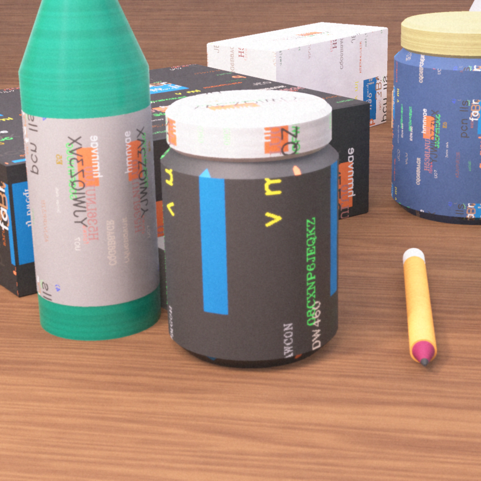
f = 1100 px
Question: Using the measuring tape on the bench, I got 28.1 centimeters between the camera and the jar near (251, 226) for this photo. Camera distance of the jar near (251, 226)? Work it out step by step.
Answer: Distance from the camera: about 28.1 cm (from the question)
There's nothing to calculate: the depth is 28.1 cm.
